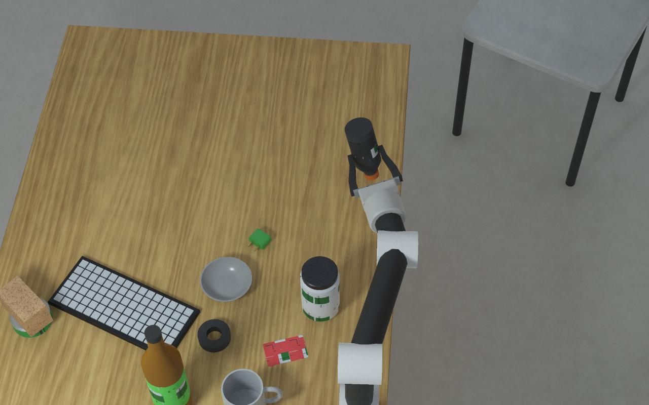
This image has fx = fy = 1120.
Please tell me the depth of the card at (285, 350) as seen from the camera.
~7.7 feet.
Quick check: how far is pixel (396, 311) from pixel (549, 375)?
~1.5 feet.
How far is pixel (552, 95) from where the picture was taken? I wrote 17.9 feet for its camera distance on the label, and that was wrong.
~11.7 feet.
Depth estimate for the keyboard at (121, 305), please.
~7.8 feet.
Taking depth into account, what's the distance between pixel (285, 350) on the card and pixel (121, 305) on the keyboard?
~1.2 feet.
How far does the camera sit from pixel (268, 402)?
~7.4 feet.
